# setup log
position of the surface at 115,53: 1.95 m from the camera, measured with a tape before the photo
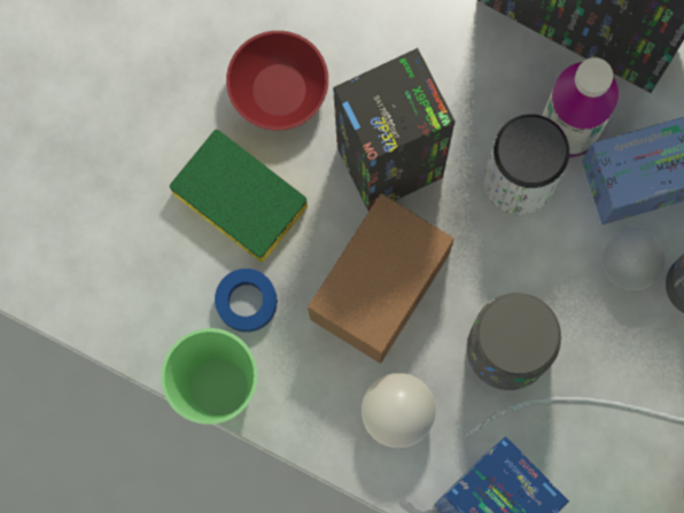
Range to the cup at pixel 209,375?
1.87 m

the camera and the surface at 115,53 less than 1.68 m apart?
nope

